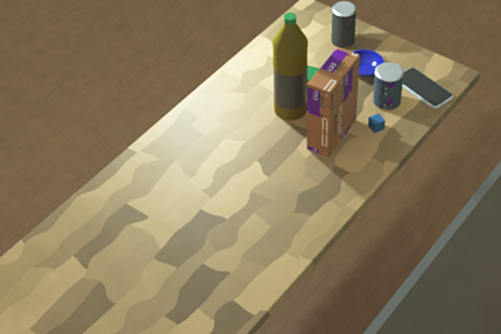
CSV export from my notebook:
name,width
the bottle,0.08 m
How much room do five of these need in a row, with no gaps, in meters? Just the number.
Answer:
0.4
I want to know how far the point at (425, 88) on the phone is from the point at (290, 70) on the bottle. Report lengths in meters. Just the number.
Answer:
0.39
